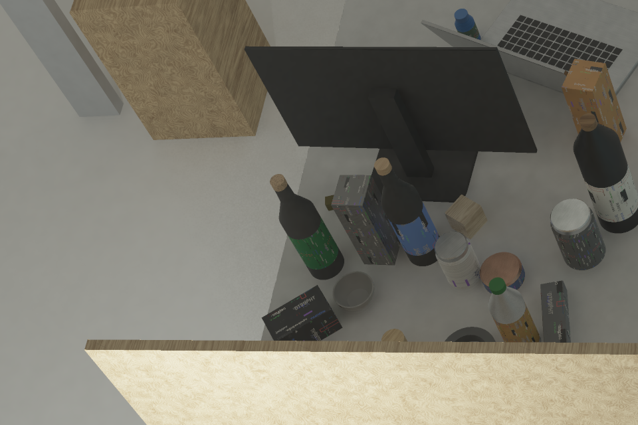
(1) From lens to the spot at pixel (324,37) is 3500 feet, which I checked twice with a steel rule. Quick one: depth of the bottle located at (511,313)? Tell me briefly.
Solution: Roughly 10.9 feet.
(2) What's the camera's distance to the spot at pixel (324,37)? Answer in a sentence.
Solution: About 17.5 feet, going by the photo. Is 3500 feet a typo?
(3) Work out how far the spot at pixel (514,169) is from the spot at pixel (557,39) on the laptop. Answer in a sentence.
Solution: The distance is about 1.1 feet.
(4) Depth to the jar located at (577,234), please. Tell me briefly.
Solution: Somewhere near 11.2 feet.
